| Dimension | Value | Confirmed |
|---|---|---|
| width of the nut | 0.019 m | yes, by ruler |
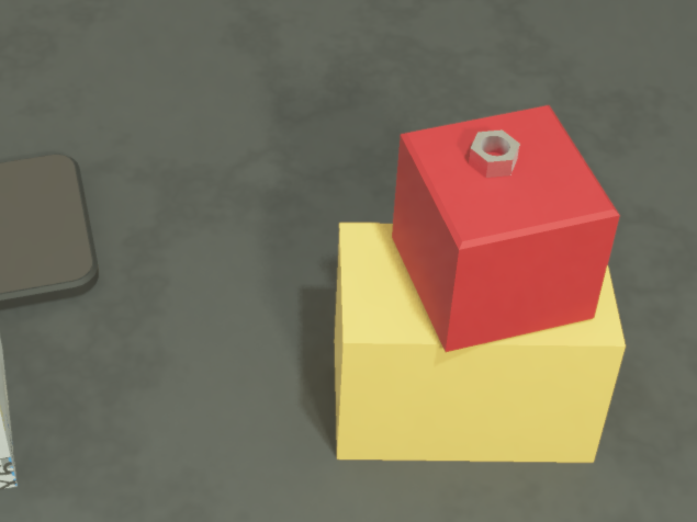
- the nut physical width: 0.019 m
